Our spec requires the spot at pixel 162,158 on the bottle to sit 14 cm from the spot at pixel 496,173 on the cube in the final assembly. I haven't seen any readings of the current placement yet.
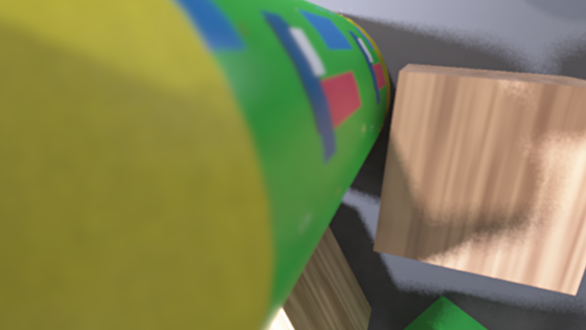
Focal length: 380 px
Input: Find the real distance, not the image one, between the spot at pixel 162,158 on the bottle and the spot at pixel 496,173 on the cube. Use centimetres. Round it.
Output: Somewhere around 9 cm.
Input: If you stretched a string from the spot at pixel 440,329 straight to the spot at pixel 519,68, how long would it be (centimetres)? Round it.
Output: Looks like 10 cm.
